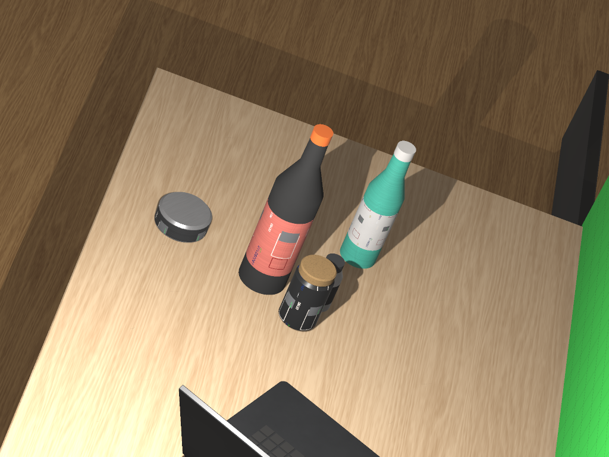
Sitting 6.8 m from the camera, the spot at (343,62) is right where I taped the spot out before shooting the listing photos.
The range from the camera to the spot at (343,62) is 6.8 m.
